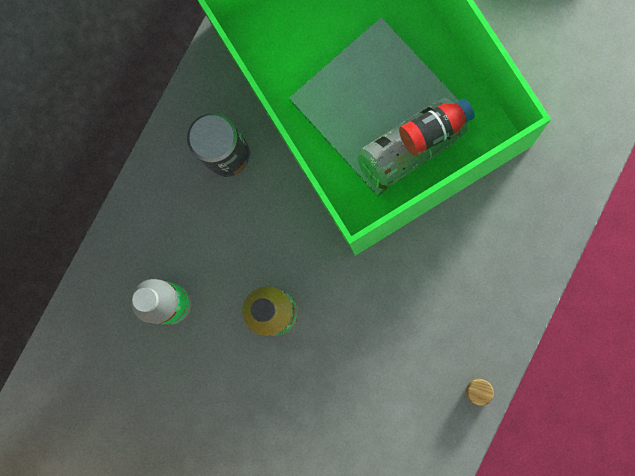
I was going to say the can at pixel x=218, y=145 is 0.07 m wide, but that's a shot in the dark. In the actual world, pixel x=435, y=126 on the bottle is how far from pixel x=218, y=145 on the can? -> About 0.29 m.
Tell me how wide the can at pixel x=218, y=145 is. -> It's about 0.06 m across.
